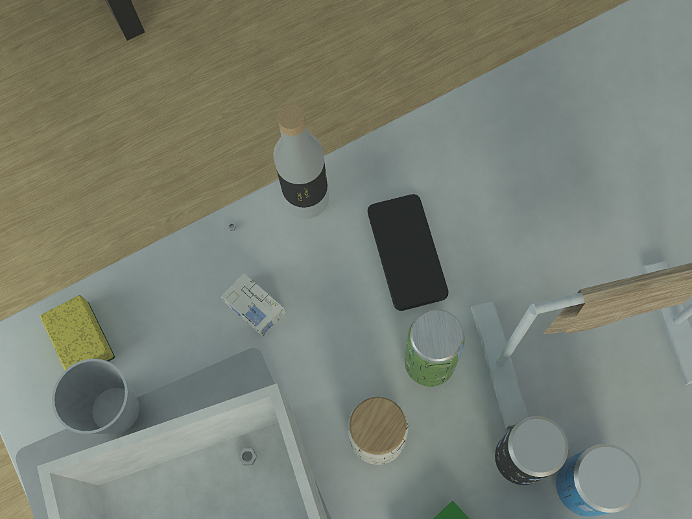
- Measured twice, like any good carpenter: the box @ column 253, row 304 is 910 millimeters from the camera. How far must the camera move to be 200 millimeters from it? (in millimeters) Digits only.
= 710
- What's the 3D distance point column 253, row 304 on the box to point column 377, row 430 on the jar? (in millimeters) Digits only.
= 196
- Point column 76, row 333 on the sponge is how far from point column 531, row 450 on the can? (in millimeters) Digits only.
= 468
